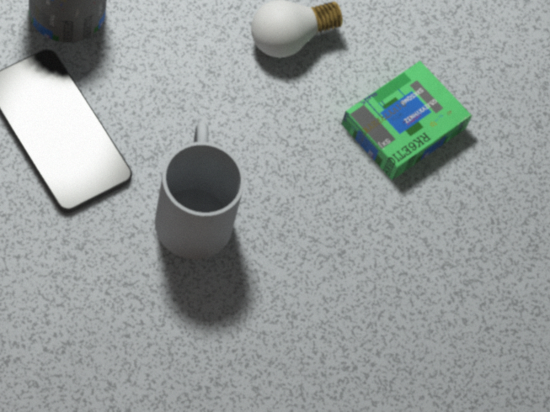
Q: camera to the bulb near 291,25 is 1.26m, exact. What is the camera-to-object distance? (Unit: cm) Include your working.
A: Distance ≈ 126.0 cm, as given
No estimate is needed, so the answer is 126.0 cm.
